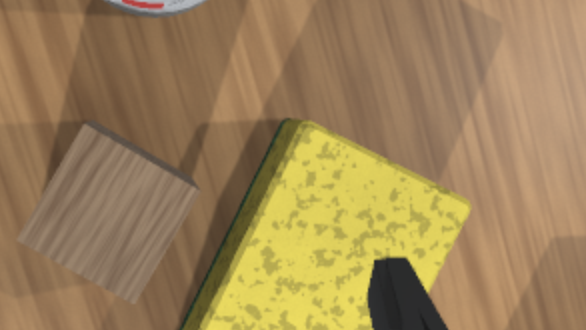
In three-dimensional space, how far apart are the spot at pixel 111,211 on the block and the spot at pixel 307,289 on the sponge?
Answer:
roughly 73 mm
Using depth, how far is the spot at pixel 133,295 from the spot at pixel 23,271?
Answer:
roughly 61 mm
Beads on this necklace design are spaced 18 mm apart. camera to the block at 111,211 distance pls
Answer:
roughly 236 mm
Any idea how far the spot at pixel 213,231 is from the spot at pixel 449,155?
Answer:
roughly 98 mm
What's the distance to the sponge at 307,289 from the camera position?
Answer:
roughly 258 mm
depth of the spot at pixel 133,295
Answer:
roughly 240 mm
